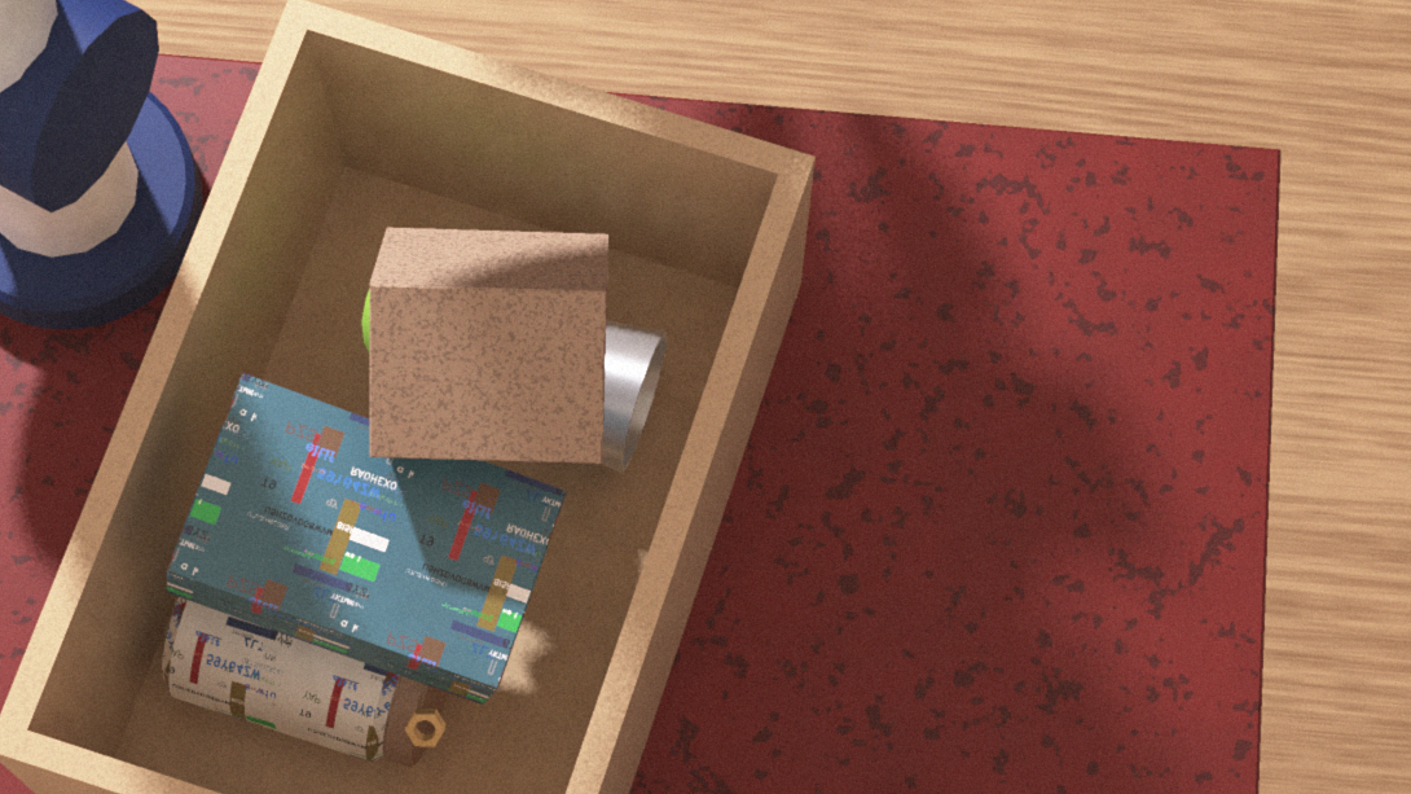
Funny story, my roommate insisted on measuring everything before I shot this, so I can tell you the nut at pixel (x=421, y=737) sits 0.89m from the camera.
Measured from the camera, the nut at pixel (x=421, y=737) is 0.89m away.
